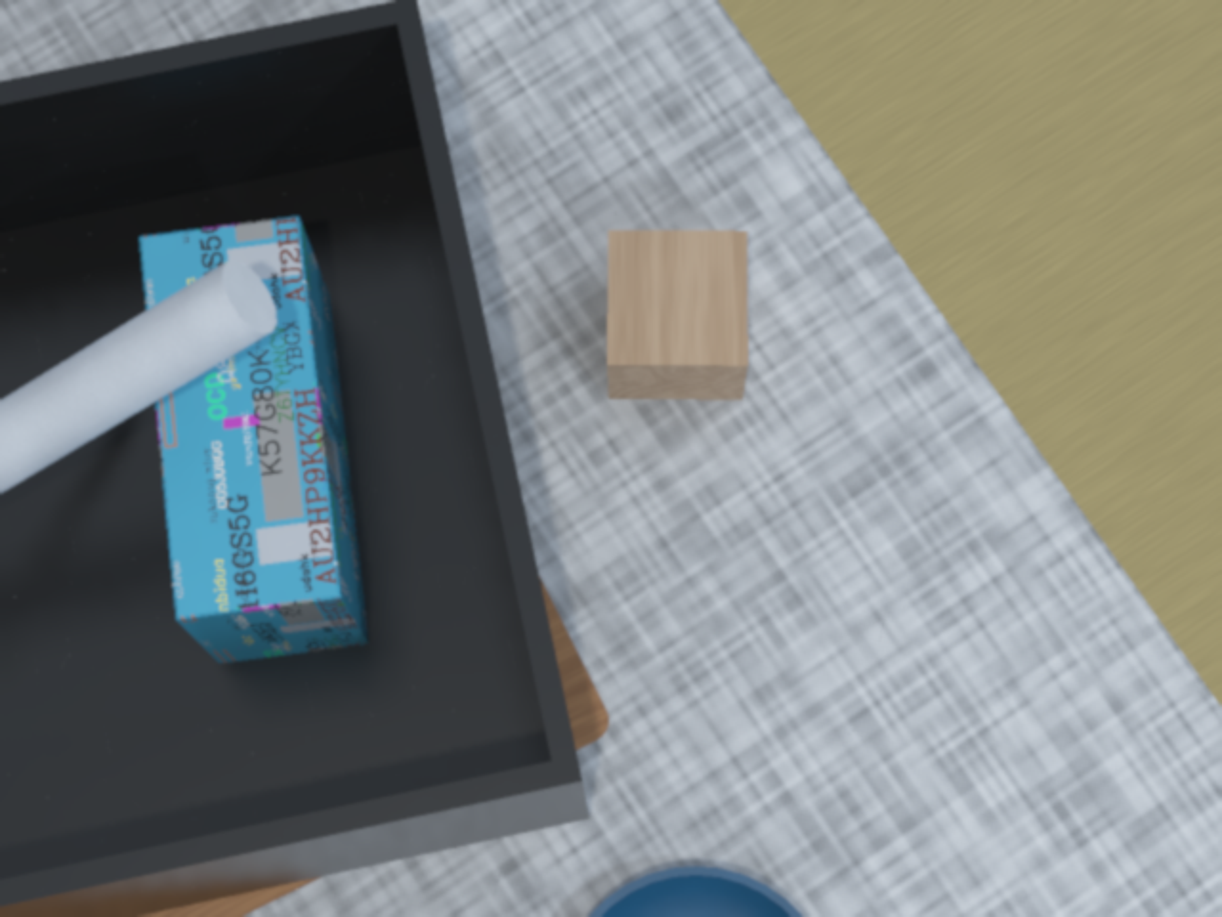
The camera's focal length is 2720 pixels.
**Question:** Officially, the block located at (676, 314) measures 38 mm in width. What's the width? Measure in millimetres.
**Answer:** 38 mm

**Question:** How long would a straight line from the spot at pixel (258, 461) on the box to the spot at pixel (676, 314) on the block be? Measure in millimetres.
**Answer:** 125 mm

